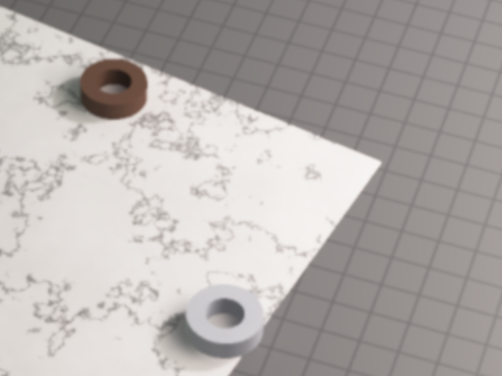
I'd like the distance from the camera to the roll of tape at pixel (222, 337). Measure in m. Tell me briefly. Maybe 1.62 m.
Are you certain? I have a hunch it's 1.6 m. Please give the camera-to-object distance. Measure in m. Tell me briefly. Around 1.62 m.
